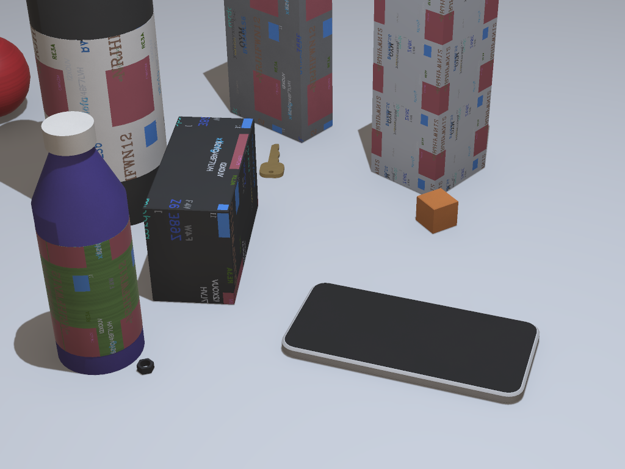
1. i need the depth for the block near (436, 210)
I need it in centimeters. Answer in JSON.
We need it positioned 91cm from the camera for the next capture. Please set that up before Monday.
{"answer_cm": 84.3}
